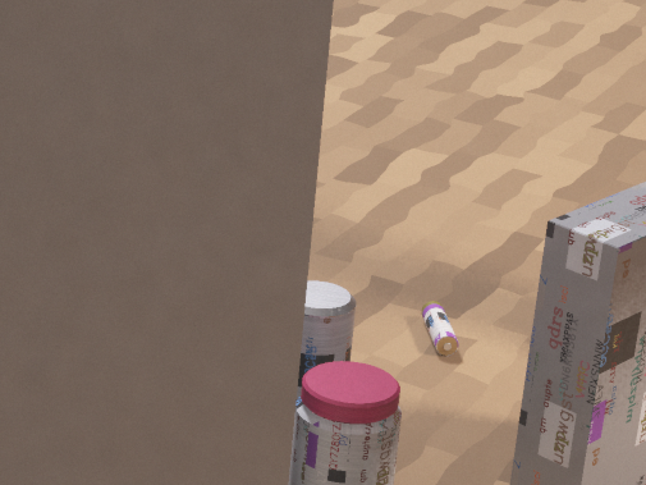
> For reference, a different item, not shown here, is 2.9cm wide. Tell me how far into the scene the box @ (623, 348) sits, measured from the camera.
146.9cm
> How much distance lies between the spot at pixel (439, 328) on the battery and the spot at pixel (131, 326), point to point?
97.3cm
